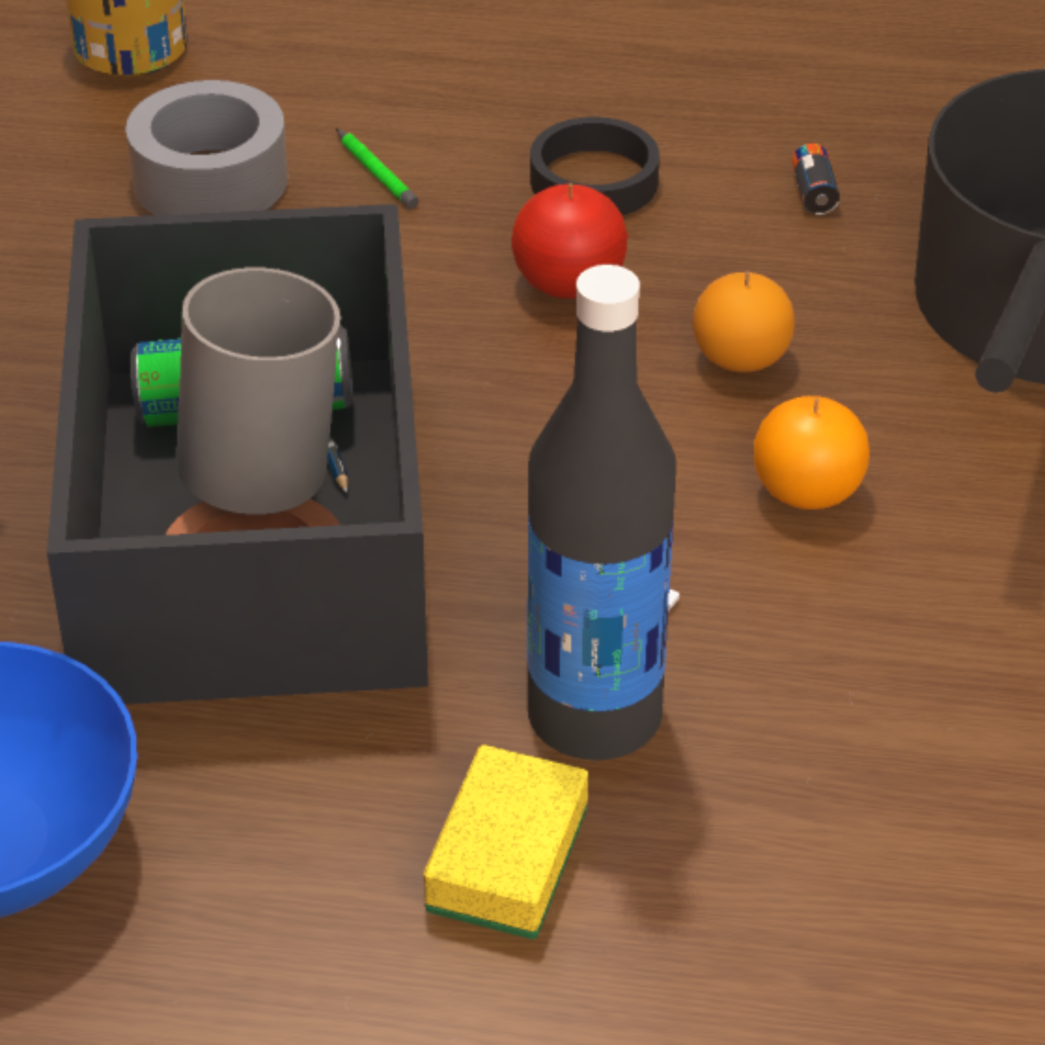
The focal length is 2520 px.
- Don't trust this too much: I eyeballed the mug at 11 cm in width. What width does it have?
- approximately 9 cm
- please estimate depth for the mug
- approximately 142 cm
